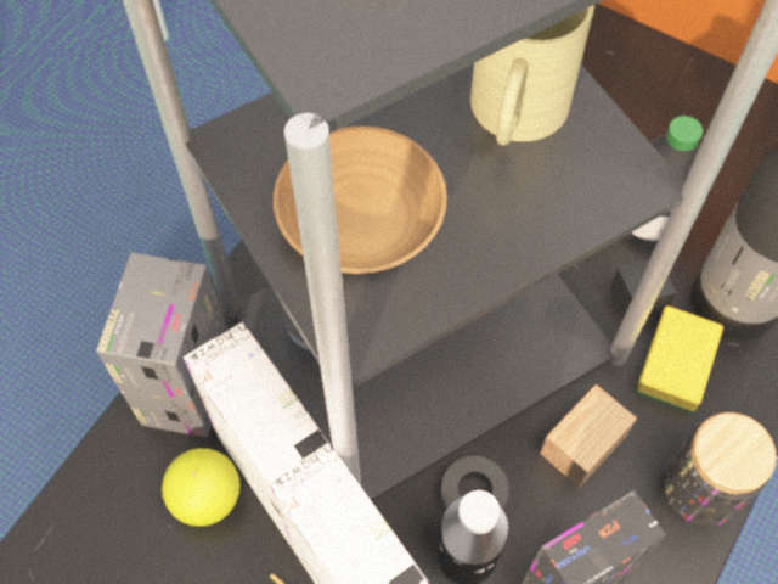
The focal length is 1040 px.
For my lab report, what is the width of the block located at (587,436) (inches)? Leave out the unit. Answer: 1.9
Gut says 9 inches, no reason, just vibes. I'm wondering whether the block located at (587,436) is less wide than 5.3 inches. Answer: yes
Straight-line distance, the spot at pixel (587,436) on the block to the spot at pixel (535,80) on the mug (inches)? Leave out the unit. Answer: 14.2
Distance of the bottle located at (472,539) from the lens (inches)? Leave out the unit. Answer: 32
